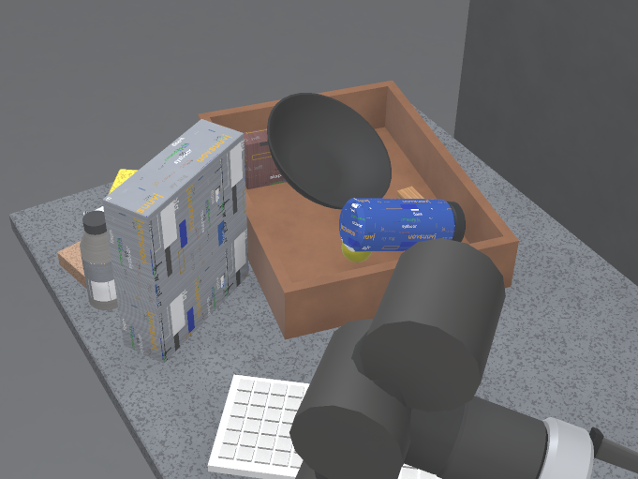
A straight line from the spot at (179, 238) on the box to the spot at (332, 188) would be 324 millimetres long.
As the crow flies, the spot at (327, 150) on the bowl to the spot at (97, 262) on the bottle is 380 millimetres.
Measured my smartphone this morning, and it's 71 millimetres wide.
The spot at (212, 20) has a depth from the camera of 3371 millimetres.
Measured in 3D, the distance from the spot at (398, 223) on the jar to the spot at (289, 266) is 158 millimetres.
